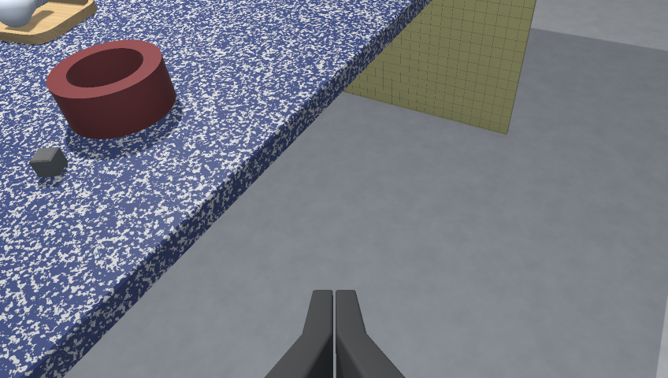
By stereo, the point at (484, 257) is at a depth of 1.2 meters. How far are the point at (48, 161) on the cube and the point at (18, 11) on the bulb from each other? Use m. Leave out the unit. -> 0.316
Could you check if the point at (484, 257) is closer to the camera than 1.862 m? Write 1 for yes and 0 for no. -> 1
